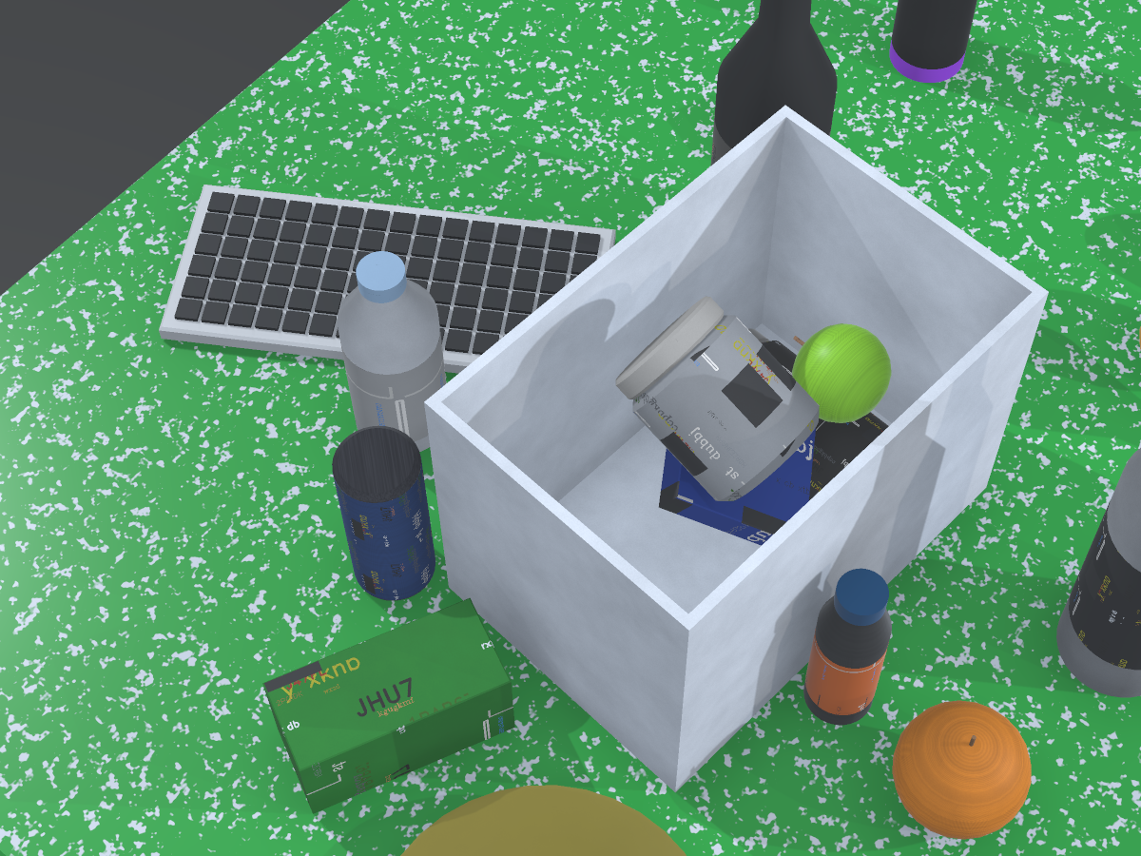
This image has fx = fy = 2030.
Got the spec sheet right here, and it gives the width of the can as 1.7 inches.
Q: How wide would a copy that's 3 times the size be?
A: 5.1 inches
